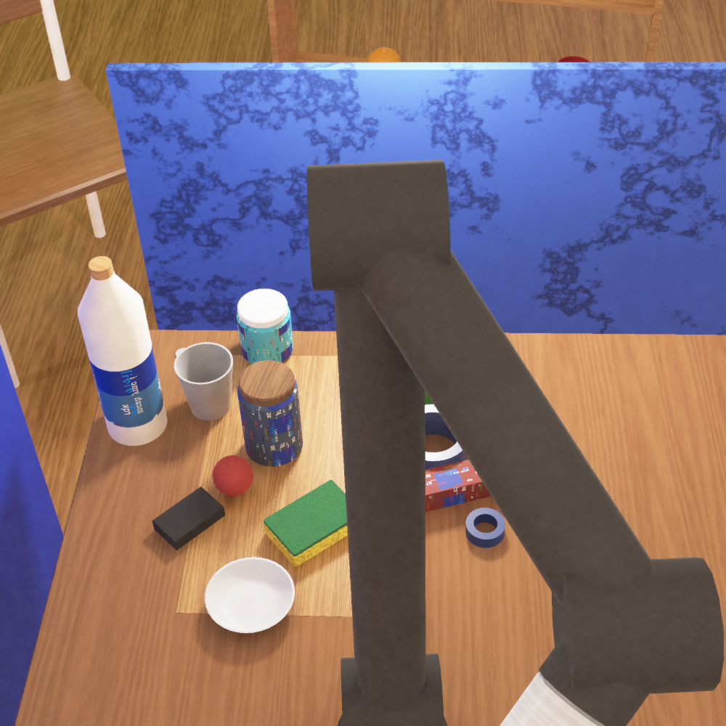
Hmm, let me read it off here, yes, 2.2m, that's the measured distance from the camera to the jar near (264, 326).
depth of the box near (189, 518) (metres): 2.01
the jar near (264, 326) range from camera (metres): 2.2
